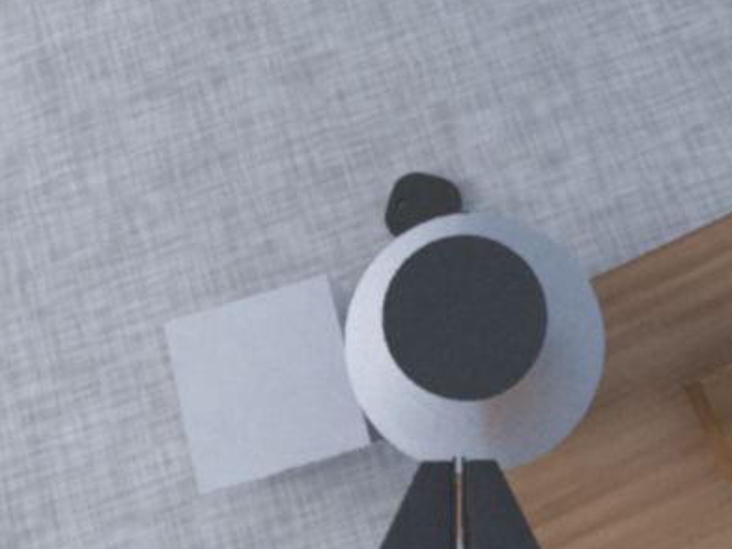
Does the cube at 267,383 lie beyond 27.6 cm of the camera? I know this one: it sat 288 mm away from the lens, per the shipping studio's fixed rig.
yep

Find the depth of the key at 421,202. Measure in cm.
34.8 cm

